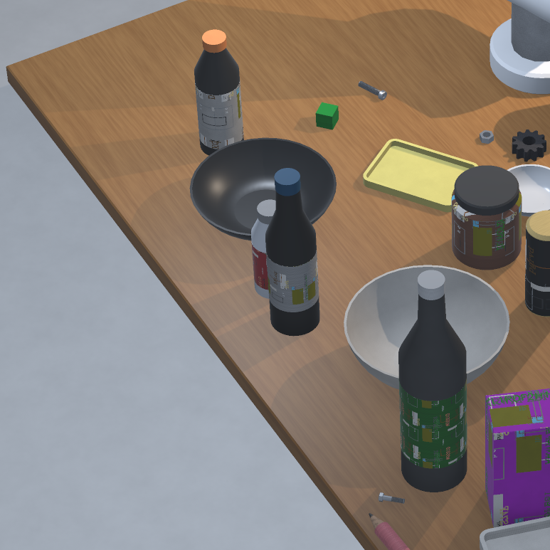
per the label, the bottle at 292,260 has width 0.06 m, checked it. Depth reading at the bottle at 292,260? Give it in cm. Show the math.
Real span = 6.0 cm (from the question)
Opposite edges: (266, 253), (315, 250)
Apparent span = √((315 − 266)² + (253 − 250)²) = 49 px
Focal length ≈ 3160 px
Depth = focal length × real span ÷ apparent span = 3160 × 6.0 ÷ 49 = 386.9 cm
